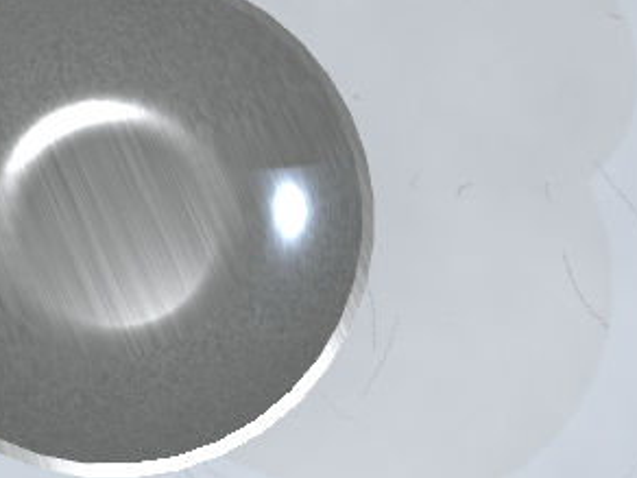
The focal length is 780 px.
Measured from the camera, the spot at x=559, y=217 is 24.2cm away.
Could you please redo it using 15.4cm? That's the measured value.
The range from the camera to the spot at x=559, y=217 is 15.4cm.
